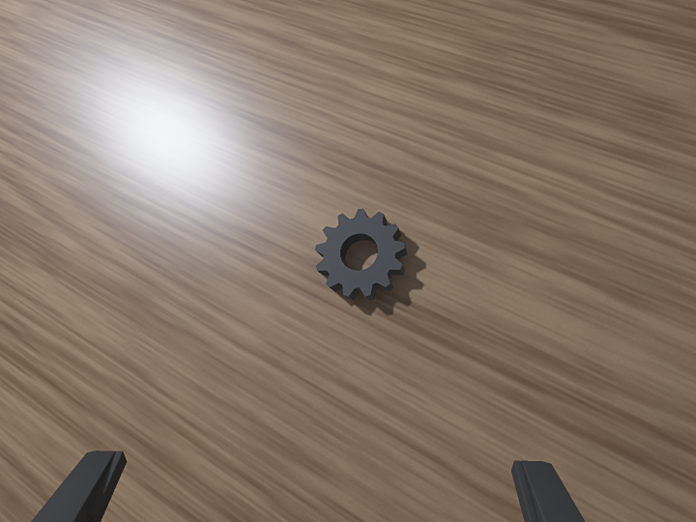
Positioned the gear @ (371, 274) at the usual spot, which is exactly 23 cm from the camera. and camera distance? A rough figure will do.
23 cm
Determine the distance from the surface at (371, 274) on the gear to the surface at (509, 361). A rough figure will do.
7 cm
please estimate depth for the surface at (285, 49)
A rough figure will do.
29 cm
